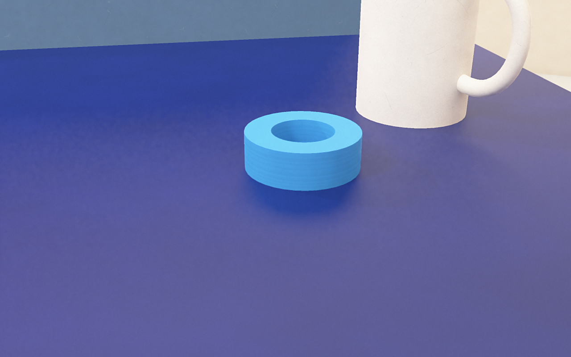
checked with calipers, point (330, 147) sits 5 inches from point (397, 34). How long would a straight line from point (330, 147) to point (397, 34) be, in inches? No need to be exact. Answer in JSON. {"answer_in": 5}
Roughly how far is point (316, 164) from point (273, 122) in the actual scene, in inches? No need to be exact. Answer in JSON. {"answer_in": 2}
